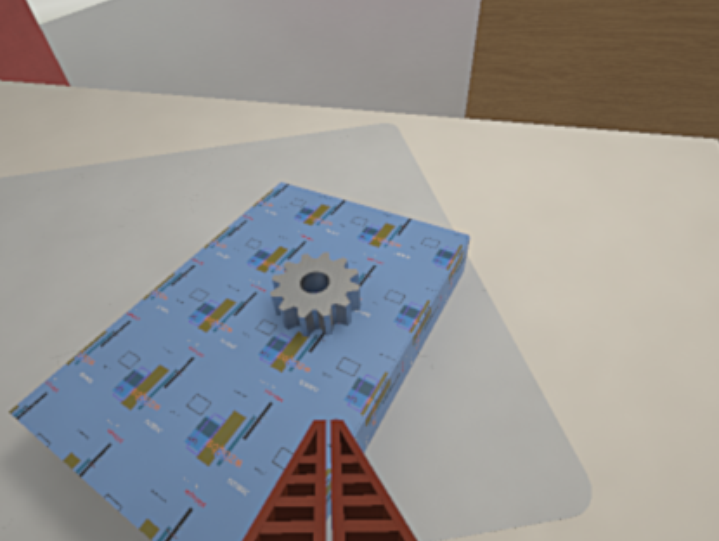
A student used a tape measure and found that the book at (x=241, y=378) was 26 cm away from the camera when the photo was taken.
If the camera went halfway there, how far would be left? 13 cm.
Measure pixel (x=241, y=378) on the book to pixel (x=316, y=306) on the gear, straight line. 6.6 cm.
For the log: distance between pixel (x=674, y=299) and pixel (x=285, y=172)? 40.9 cm.
